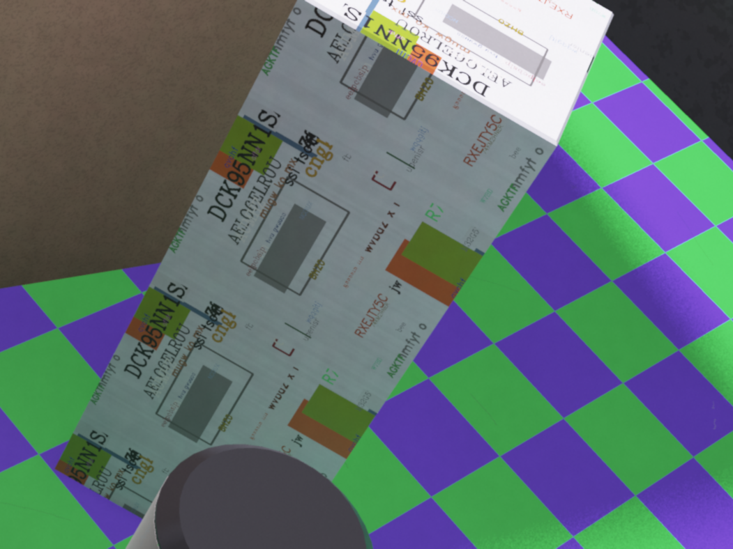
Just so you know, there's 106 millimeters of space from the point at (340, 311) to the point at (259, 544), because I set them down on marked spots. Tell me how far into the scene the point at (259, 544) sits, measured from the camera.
approximately 462 millimeters
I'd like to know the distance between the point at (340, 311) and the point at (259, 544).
106 millimeters
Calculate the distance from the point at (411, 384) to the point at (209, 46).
approximately 154 millimeters
